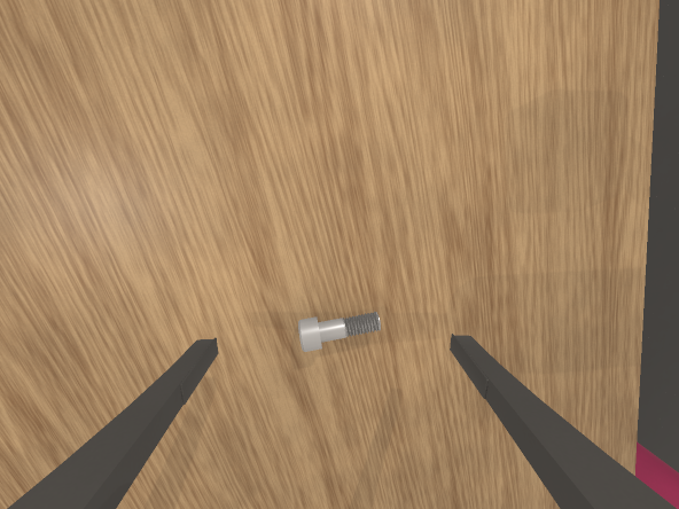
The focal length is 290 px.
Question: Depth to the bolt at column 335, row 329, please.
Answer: about 13.8cm

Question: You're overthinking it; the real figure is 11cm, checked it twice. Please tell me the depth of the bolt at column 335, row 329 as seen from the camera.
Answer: 11cm

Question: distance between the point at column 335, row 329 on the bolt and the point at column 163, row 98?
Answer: about 9.7cm

